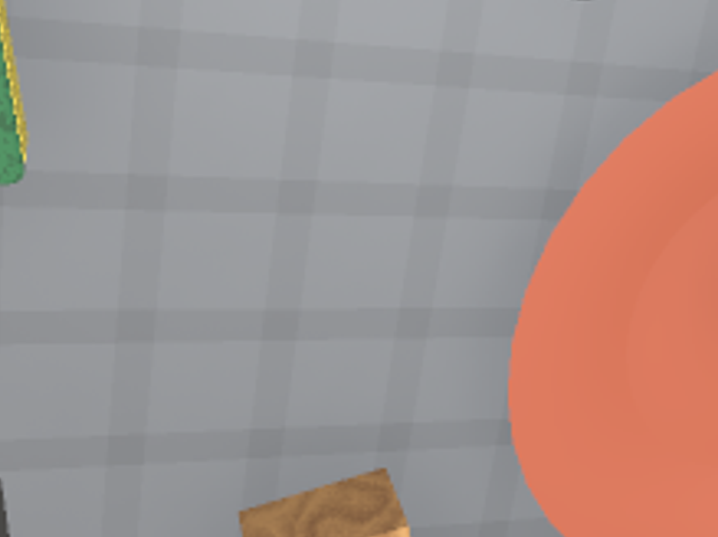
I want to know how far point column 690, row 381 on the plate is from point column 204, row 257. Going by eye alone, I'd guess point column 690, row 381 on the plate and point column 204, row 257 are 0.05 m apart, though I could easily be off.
The vector from point column 690, row 381 on the plate to point column 204, row 257 has a length of 0.187 m.

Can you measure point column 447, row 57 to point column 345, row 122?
The Euclidean distance from point column 447, row 57 to point column 345, row 122 measures 0.037 m.

